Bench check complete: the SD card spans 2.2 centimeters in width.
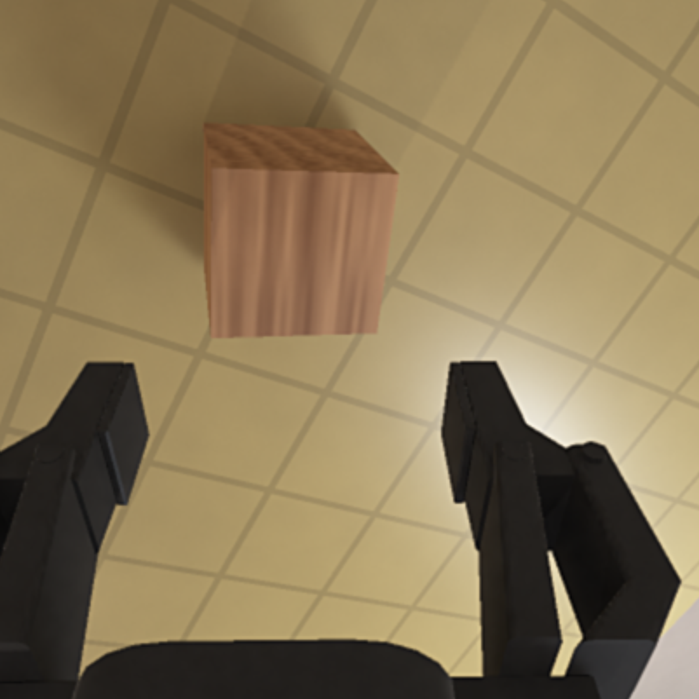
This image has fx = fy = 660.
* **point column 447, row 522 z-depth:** 30.2 centimeters
